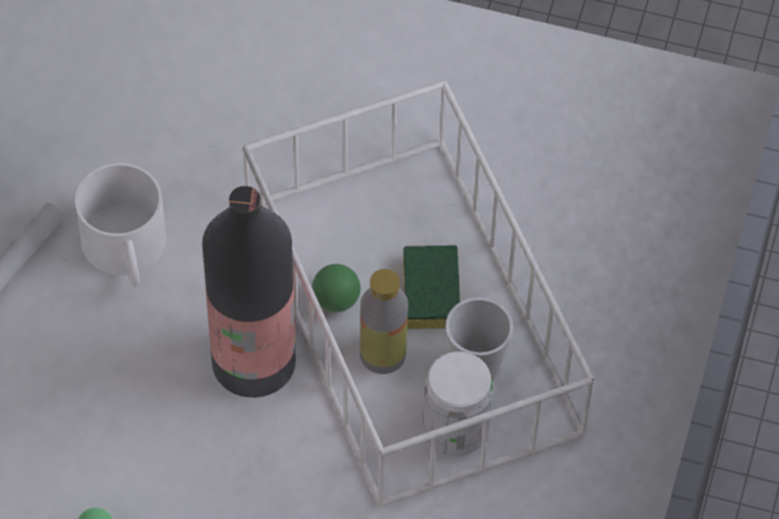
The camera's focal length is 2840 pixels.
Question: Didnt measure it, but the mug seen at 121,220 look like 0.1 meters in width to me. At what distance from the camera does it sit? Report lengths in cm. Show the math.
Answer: Actual size ≈ 9.0 cm
Endpoints: (78, 229), (164, 220)
Size in pixels = √((164 - 78)² + (229 - 220)²) = 86 px
Distance from the camera = focal length × actual size / size in pixels = 2840 × 9.0 / 86 = 297.2 cm
